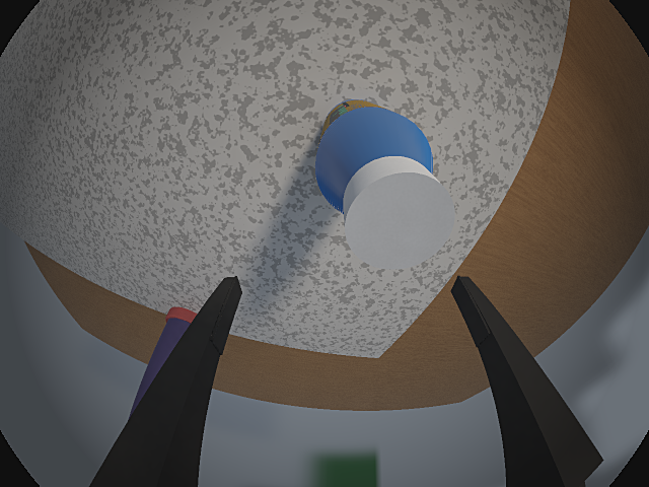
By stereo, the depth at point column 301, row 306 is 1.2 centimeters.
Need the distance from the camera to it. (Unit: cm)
I think there's been a mix-up: it looks like 30.7 centimeters, not 1.2 centimeters.
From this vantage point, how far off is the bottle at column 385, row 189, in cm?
about 5.1 centimeters
